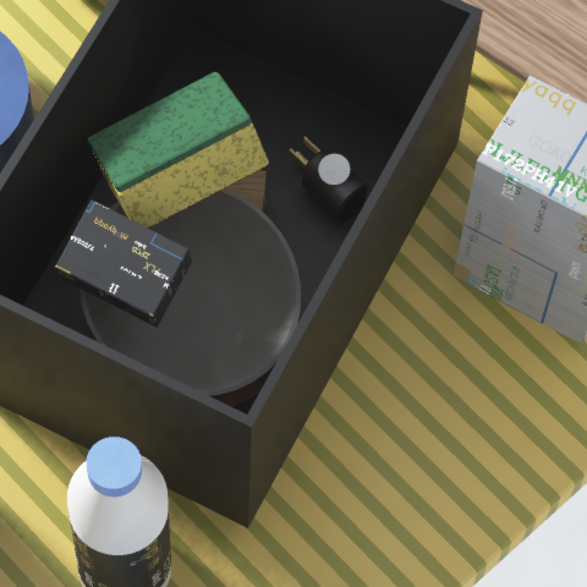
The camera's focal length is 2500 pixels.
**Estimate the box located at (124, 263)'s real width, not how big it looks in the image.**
about 0.05 metres

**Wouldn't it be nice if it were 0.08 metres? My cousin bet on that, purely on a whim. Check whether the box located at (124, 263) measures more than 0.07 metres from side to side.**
nope

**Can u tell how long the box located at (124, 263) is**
about 0.07 metres

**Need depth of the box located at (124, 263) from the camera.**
about 1.45 metres

